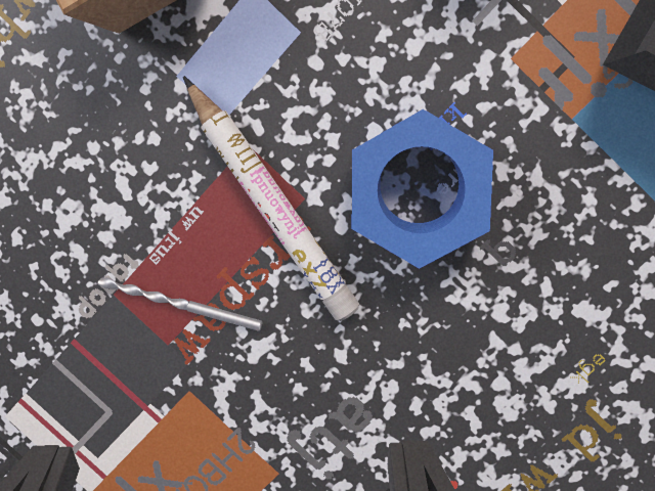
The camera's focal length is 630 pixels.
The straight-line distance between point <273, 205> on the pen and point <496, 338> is 3.2 inches.
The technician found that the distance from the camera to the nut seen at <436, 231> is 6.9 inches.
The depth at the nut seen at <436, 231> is 6.9 inches.
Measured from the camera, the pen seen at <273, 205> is 7.5 inches away.
